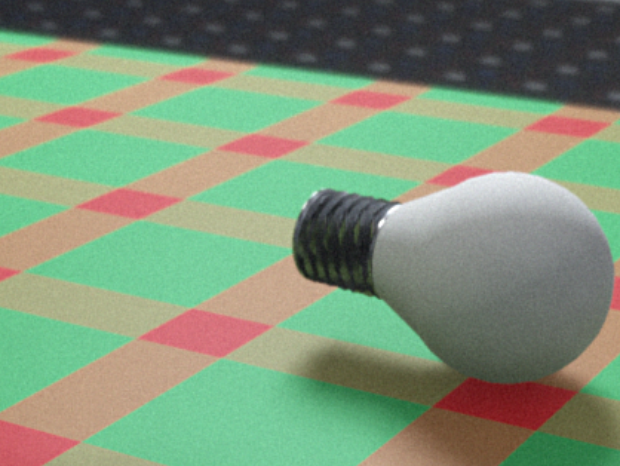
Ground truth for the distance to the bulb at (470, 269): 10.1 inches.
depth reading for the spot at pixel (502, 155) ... 16 inches
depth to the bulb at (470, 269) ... 10.1 inches
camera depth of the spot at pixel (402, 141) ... 16.5 inches
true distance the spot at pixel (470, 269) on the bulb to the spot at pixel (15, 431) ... 2.9 inches
